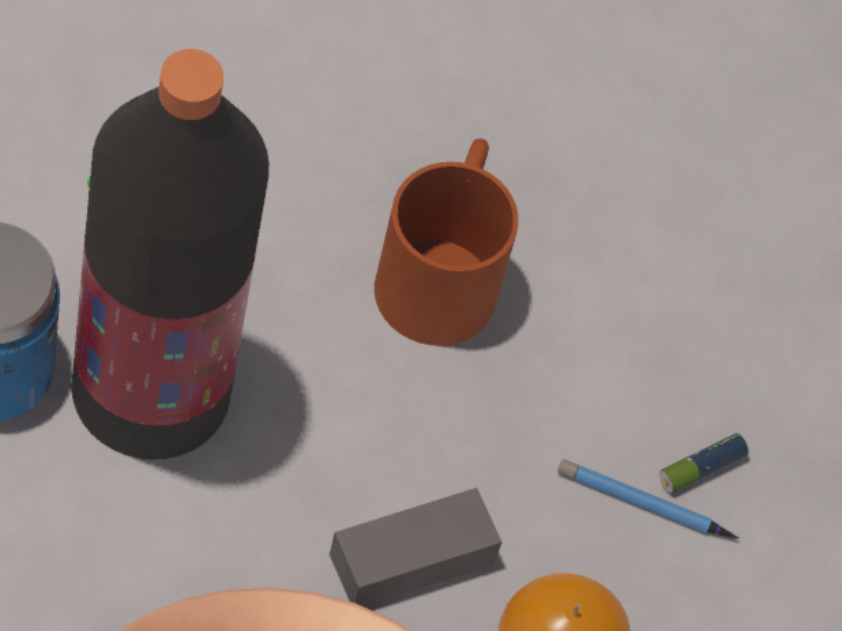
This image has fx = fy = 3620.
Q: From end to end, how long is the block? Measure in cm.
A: 9
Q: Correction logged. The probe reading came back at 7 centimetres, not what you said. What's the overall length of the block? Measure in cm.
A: 7
